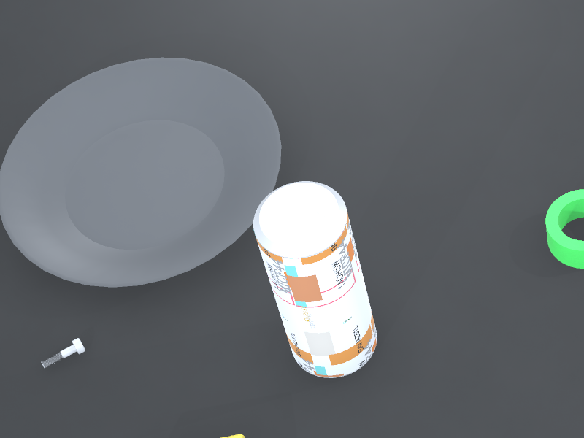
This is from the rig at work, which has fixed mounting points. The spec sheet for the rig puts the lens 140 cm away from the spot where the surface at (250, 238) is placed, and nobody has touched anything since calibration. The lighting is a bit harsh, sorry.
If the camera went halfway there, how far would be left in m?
0.7
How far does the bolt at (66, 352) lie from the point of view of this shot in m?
1.355
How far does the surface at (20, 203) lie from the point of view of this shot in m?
1.436
